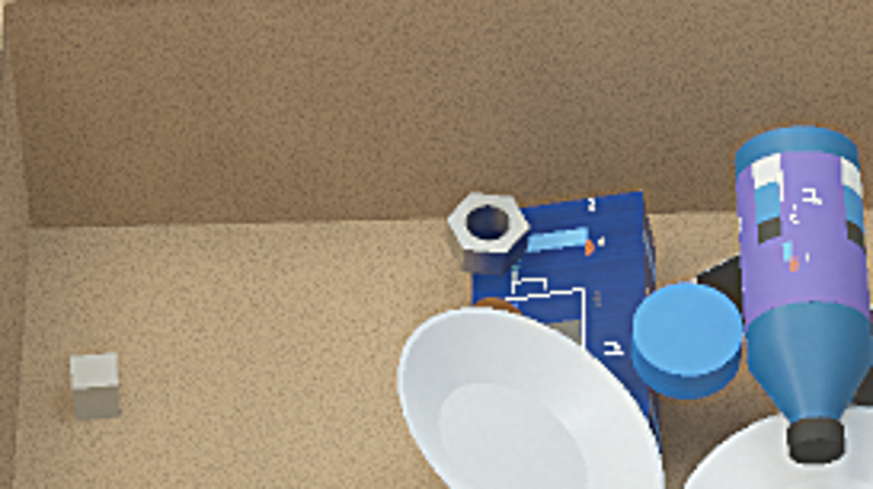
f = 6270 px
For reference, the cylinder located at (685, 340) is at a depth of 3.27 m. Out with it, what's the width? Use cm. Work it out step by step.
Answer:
Distance ≈ 327.0 cm, as given
Endpoints: (634, 341), (740, 341)
Size in the image = 740 − 634 = 106 px
Actual size = distance × size in the image / focal length = 327.0 × 106 / 6270 = 5.5 cm
